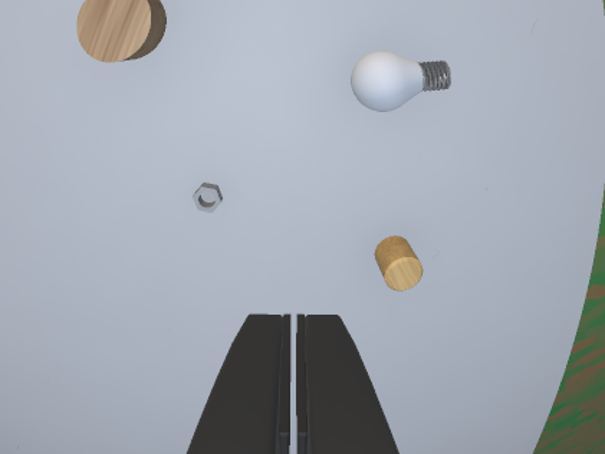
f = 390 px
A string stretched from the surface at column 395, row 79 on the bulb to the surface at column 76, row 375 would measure 29.4 centimeters.
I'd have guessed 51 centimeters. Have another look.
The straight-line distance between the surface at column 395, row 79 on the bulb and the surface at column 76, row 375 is 29.4 centimeters.
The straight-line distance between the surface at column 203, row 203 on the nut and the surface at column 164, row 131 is 4.2 centimeters.
